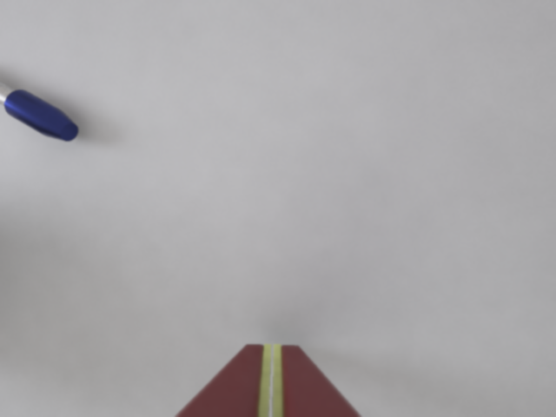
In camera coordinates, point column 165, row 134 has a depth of 102 mm.
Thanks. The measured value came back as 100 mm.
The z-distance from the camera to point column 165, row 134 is 100 mm.
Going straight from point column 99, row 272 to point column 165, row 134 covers 52 mm.
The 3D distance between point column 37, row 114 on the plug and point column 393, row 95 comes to 102 mm.
